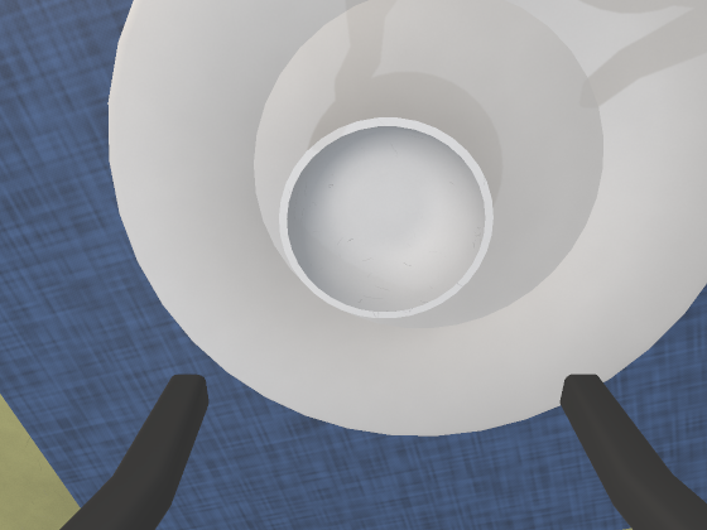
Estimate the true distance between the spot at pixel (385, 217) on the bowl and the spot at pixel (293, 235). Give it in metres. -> Just about 0.04 m.
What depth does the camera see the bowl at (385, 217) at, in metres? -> The camera is 0.23 m from the bowl at (385, 217).
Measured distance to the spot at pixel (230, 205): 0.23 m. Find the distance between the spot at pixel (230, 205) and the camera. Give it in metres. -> Based on your figure, 0.23 m.
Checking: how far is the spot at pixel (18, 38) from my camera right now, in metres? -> That's 0.21 m.
